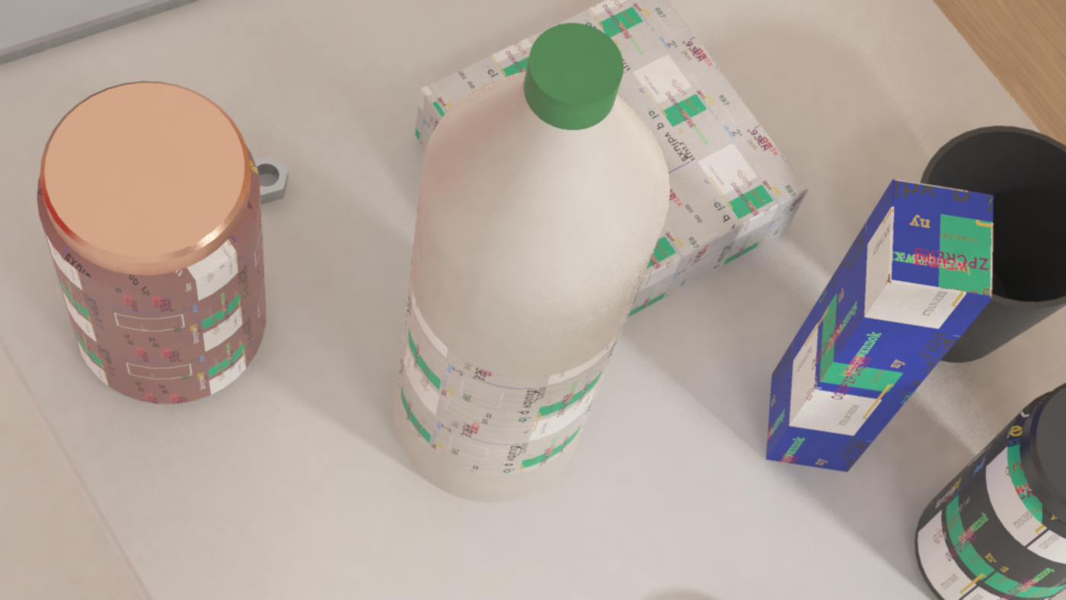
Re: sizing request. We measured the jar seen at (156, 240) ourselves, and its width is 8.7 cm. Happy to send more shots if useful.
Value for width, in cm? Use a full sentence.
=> The true width of the jar seen at (156, 240) is 8.7 cm.
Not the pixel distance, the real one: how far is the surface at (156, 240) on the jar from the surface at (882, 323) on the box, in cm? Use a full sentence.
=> Taking depth into account, the surface at (156, 240) on the jar and the surface at (882, 323) on the box are 28.4 cm apart.
